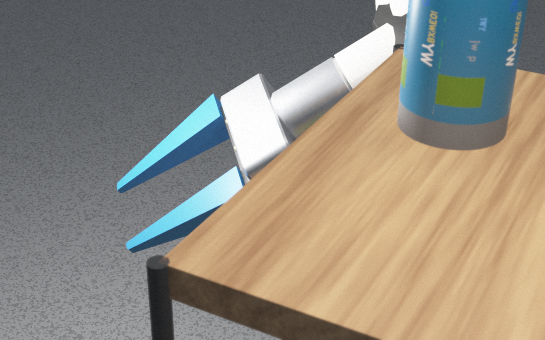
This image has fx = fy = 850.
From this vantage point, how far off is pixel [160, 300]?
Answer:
13.9 in or so.
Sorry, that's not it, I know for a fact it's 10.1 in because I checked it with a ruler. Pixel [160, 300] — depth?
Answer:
The answer is 10.1 in.
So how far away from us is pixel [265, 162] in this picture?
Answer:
18.4 in.
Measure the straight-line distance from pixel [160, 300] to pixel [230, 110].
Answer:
It comes to 10.2 in.
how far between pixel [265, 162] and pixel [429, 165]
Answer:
I get 6.8 in.
